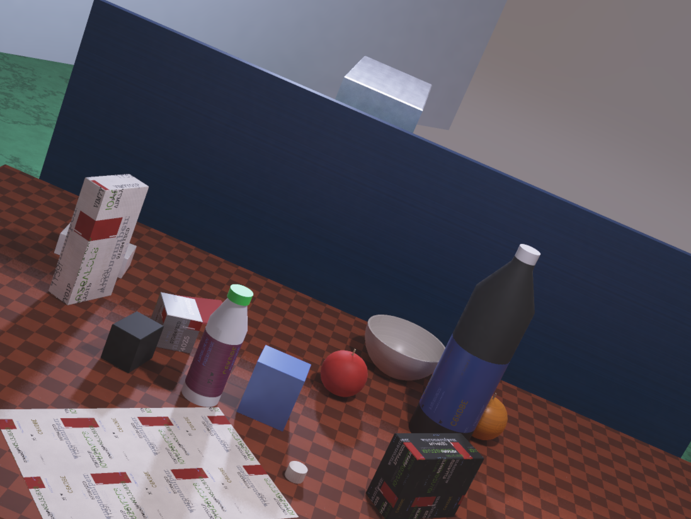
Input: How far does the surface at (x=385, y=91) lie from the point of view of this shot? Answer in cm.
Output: around 358.6cm
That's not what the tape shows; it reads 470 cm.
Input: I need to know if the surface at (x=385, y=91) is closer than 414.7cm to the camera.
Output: no
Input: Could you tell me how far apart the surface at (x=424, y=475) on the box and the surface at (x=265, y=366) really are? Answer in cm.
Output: around 31.8cm
